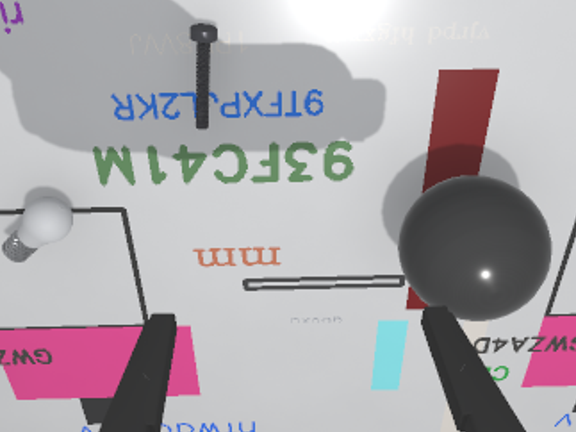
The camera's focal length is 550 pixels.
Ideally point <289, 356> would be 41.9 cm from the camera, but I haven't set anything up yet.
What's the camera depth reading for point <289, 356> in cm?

I'd estimate 34 centimeters.

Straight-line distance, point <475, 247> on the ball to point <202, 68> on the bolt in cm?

I'd say 13.5 centimeters.

